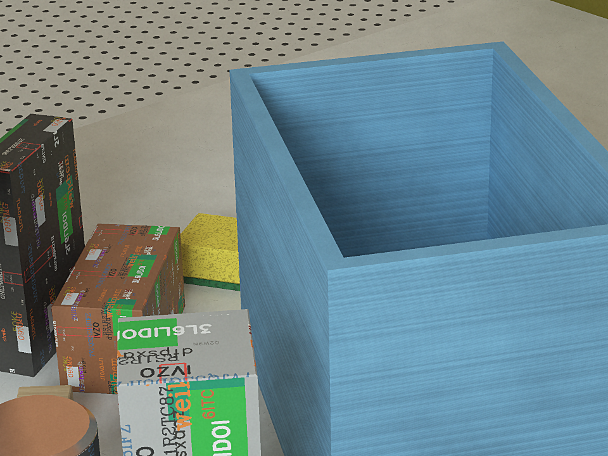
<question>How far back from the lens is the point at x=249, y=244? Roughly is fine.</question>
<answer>Approximately 112 cm</answer>
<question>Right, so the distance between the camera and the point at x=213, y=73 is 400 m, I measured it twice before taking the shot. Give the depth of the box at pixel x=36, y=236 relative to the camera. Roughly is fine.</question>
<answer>Approximately 115 cm</answer>
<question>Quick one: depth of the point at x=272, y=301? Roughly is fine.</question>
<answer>Approximately 105 cm</answer>
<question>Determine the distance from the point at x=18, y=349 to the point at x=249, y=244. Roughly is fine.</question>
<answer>Approximately 19 cm</answer>
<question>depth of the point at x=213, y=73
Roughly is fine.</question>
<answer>That 400 m doesn't fit this picture. I'd estimate 404 cm.</answer>
